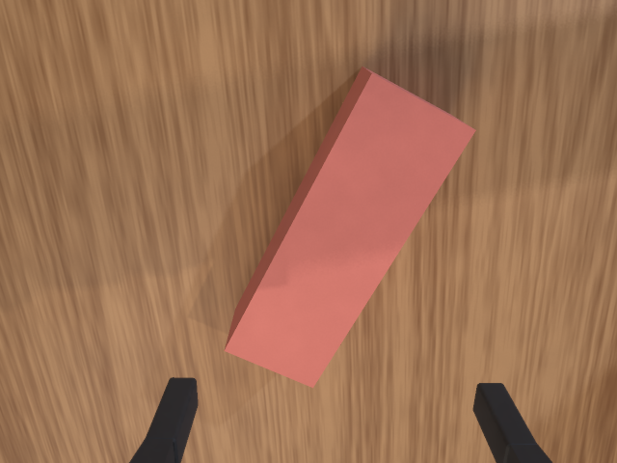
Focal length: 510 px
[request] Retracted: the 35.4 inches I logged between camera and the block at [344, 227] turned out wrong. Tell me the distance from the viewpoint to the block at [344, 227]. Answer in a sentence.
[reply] It's roughly 9.1 inches from the lens.
